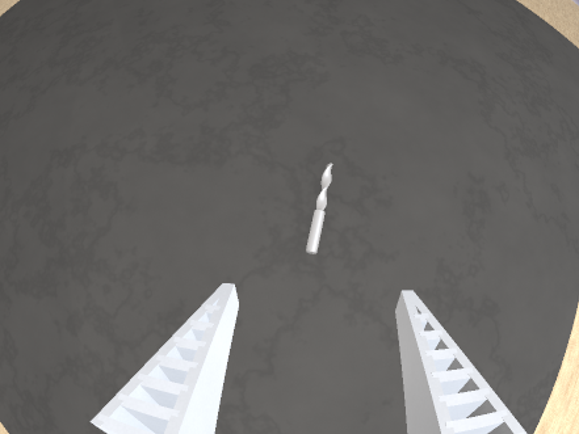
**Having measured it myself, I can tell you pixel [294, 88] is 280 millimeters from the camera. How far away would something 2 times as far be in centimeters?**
That comes to 56 centimeters.

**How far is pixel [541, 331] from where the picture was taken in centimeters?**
Depth: 21 centimeters.

